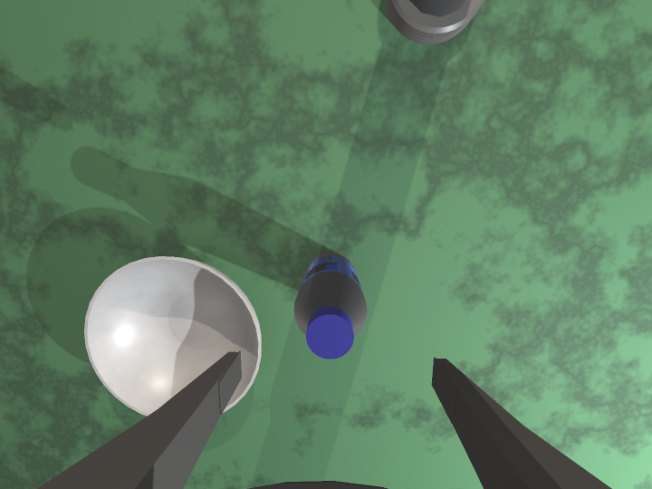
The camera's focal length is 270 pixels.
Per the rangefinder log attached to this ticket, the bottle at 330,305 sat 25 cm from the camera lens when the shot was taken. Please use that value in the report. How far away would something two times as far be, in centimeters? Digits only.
50
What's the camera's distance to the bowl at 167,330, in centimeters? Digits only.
42.8
